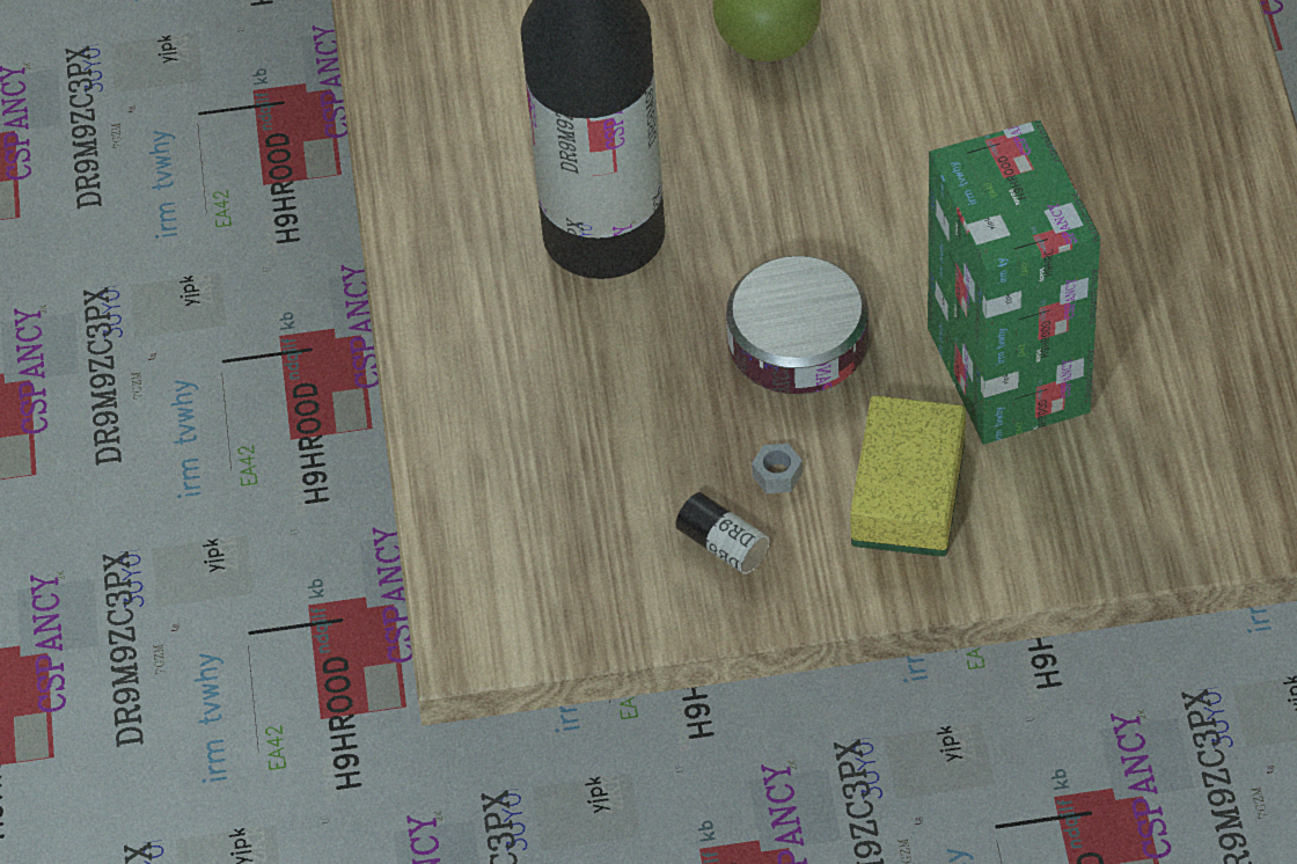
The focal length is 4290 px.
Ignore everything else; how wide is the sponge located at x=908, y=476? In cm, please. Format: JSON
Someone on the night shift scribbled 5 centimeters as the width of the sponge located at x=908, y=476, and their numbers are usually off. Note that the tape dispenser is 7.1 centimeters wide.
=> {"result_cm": 6}
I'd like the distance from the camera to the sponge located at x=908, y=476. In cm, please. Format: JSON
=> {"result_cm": 249}
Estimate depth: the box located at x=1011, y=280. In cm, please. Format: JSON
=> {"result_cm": 242}
